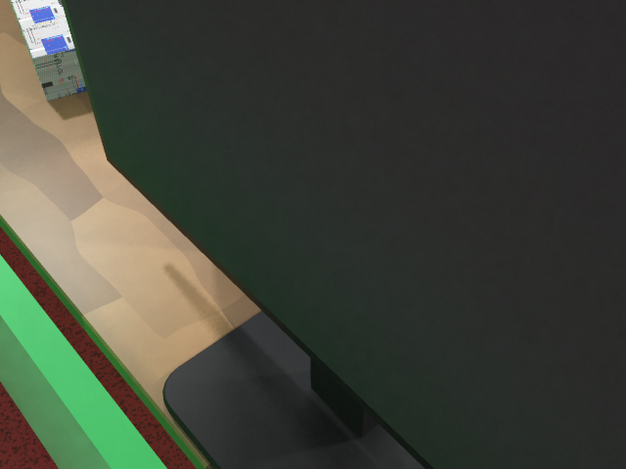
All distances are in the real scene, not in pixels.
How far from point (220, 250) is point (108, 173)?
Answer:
roughly 261 mm
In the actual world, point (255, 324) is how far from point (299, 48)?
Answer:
roughly 311 mm
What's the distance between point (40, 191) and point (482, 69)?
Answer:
roughly 567 mm
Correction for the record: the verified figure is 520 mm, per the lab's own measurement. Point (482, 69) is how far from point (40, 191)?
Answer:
520 mm
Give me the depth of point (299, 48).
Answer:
roughly 281 mm
